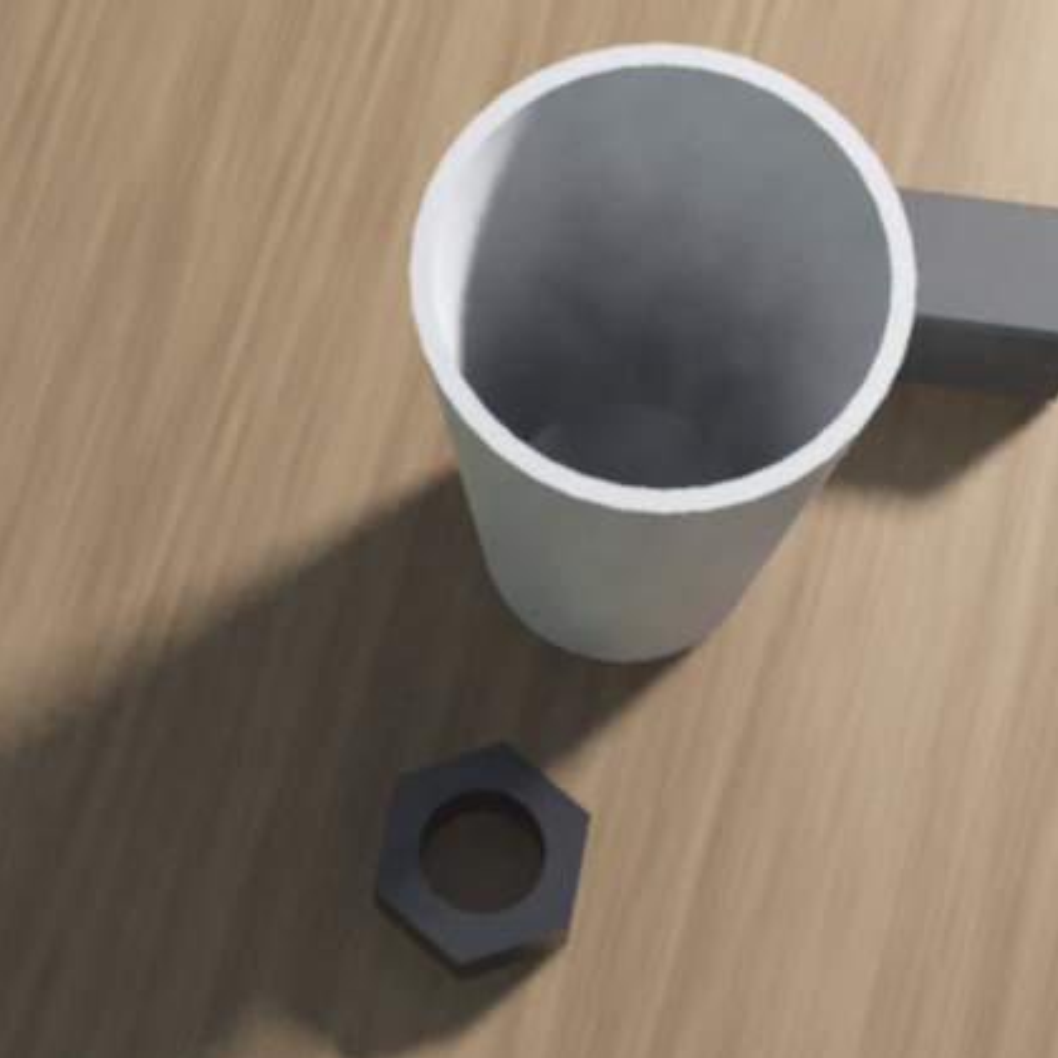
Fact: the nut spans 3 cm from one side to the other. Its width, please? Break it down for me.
Physical span ≈ 3.0 cm (your figure)
So the width is 3.0 cm.
